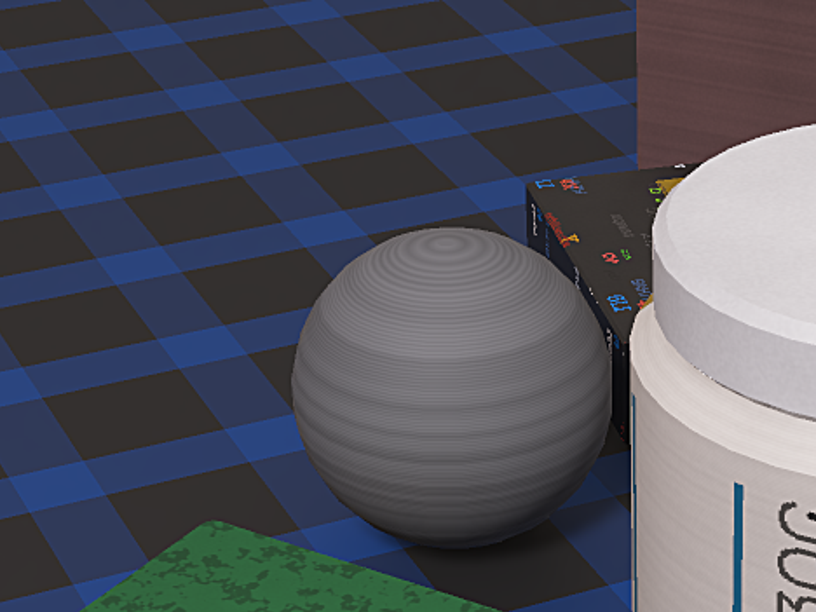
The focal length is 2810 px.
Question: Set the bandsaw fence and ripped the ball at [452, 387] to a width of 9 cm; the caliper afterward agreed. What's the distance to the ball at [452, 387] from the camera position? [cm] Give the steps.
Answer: True span ≈ 9.0 cm, as given
Opposite edges: (292, 388), (611, 388)
Apparent span = 611 - 292 = 319 px
Depth = focal length × true span / apparent span = 2810 × 9.0 / 319 = 79.3 cm
